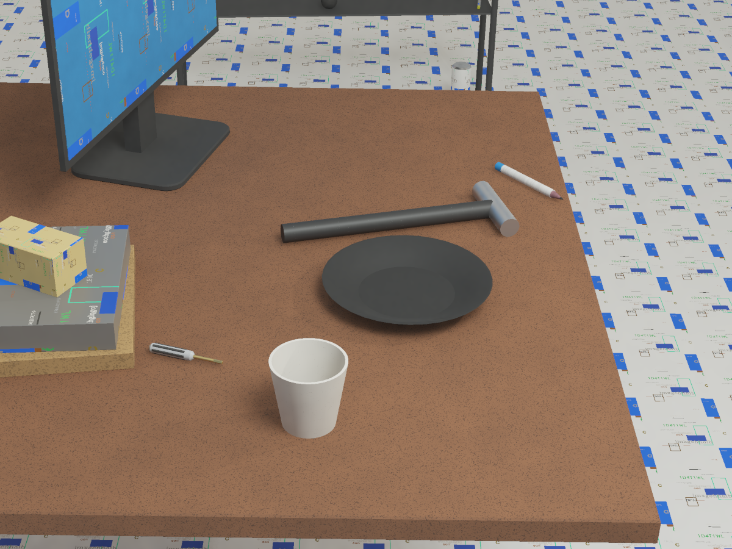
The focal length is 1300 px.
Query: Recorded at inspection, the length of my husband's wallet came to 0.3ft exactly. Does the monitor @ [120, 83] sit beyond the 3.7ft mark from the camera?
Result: yes
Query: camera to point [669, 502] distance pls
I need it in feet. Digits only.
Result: 7.4
